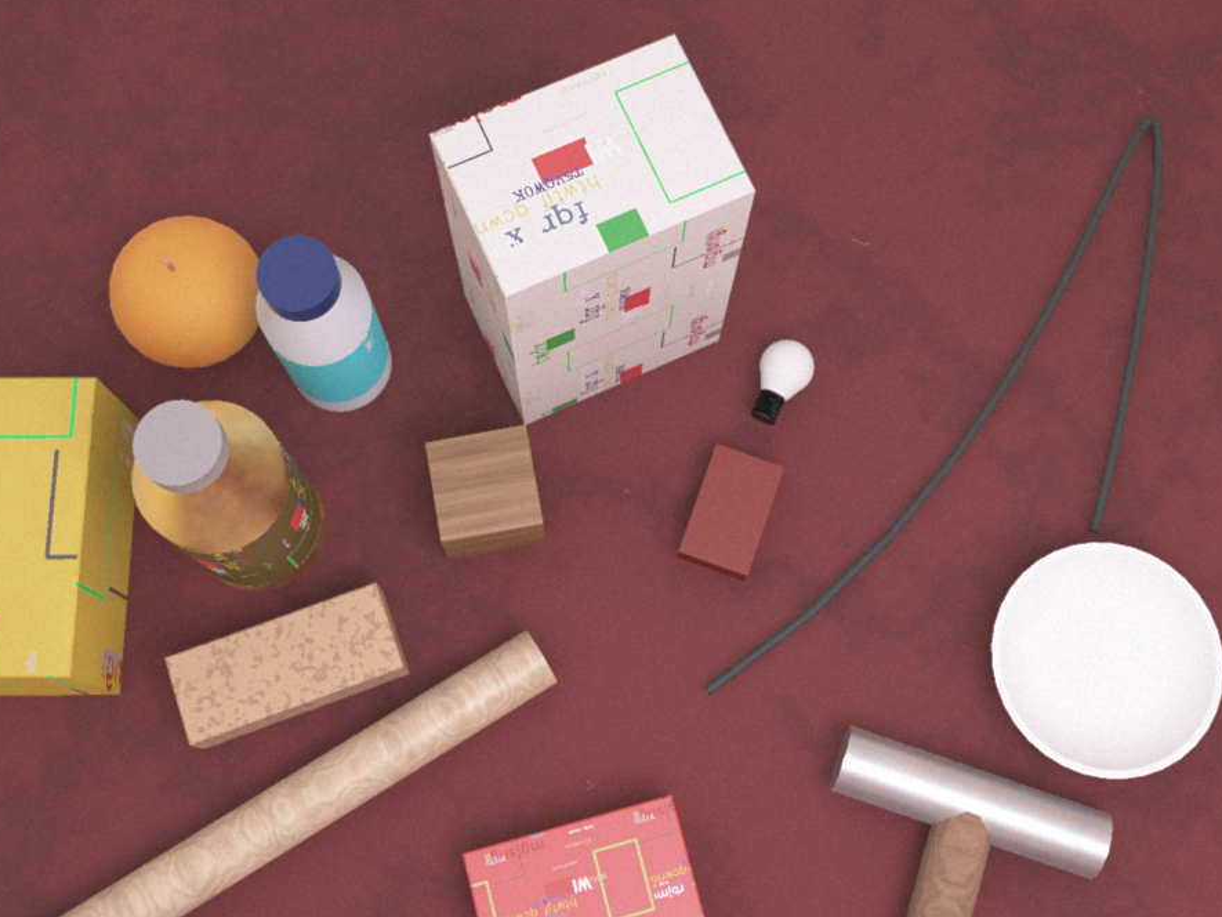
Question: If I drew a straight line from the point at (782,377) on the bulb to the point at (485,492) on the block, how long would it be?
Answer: ~138mm.

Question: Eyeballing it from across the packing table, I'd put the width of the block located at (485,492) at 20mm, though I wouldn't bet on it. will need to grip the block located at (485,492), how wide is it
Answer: ~41mm.

